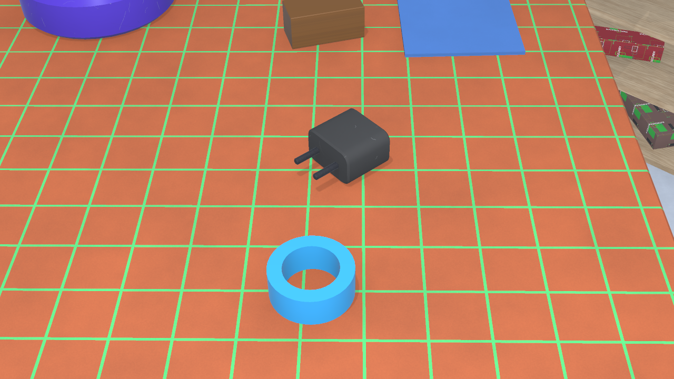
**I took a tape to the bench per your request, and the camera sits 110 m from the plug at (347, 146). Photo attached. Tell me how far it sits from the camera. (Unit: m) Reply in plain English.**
Roughly 0.532 m. The 110 m figure must have the wrong number or unit.

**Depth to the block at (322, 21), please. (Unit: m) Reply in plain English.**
The block at (322, 21) sits about 0.648 m away.

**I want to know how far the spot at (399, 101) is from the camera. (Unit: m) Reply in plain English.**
It's roughly 0.607 m from the lens.

